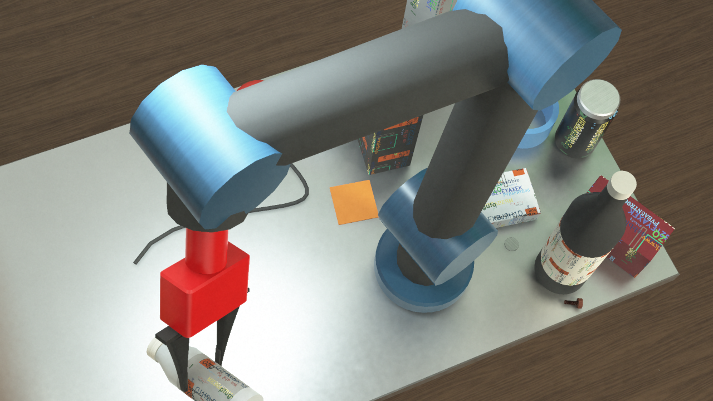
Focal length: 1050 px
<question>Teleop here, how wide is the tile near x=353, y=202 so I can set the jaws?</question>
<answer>5.8cm</answer>
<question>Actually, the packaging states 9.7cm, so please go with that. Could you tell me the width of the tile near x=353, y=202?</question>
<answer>9.7cm</answer>
